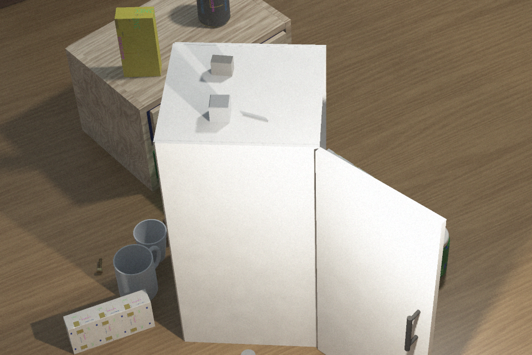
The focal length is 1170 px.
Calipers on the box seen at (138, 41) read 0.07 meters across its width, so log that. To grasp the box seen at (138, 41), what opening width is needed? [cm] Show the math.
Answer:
Actual size ≈ 7.0 cm (as stated)
Answer: 7.0 cm
